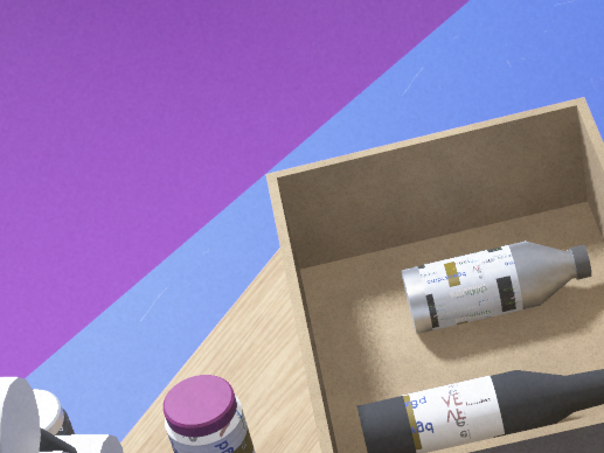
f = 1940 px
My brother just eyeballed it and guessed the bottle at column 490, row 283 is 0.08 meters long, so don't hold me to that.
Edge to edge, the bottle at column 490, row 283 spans 0.06 meters.
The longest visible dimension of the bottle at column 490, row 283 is 0.17 meters.
